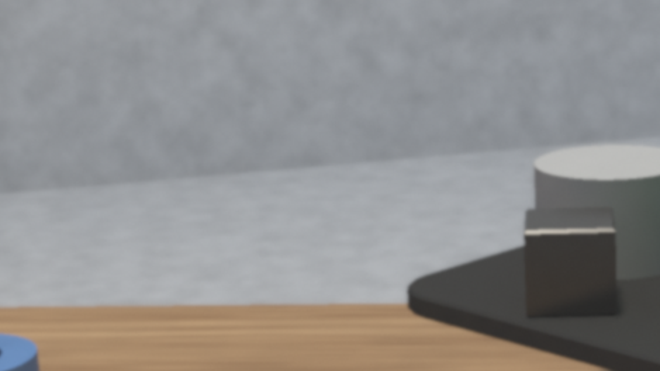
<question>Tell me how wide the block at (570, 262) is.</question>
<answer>1.1 inches.</answer>
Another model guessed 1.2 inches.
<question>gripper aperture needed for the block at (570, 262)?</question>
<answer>1.1 inches.</answer>
